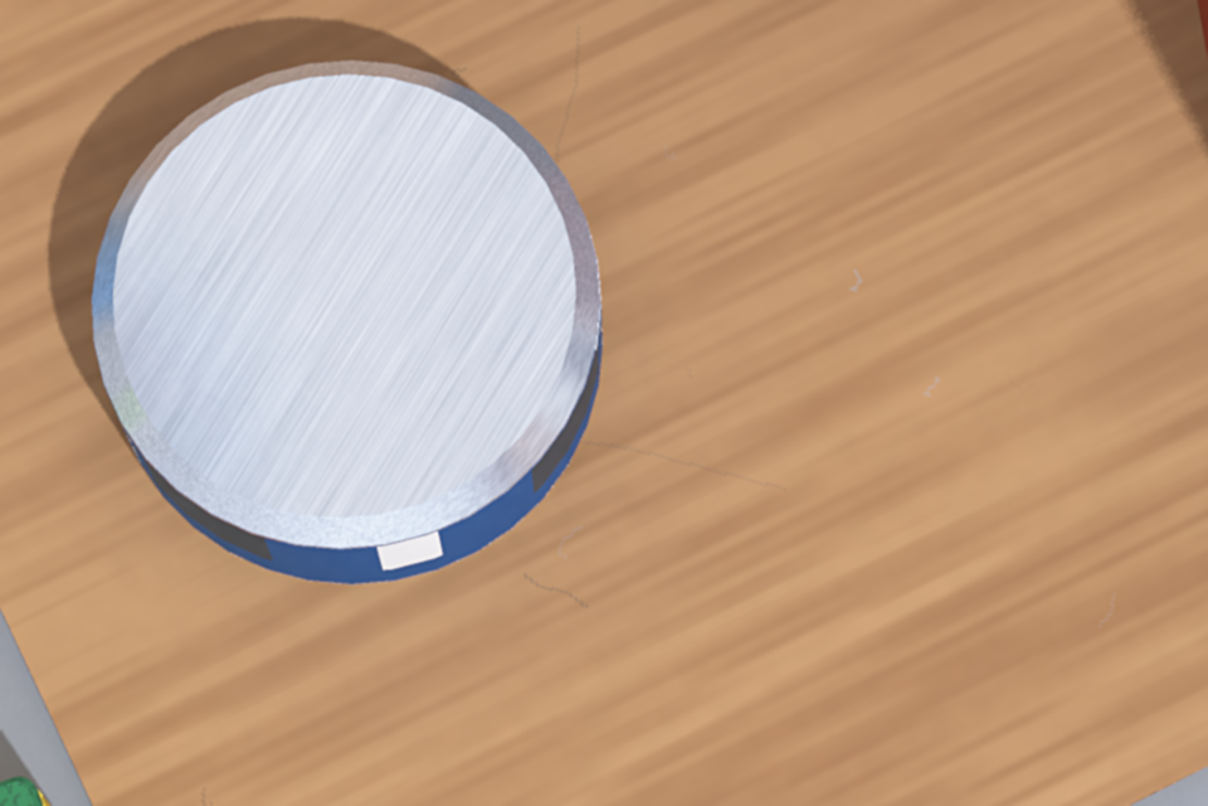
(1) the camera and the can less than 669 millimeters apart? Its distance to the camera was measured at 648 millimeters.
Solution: Yes
